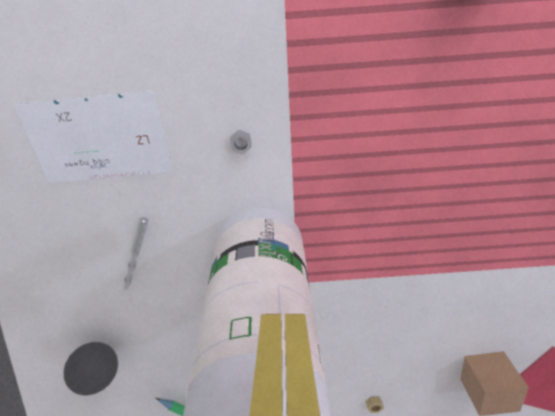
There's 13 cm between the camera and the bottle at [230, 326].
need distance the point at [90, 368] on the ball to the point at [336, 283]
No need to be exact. 16 cm
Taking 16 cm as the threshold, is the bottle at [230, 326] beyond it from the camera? no
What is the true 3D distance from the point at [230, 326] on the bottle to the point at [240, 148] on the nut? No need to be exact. 9 cm
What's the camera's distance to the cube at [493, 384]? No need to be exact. 25 cm
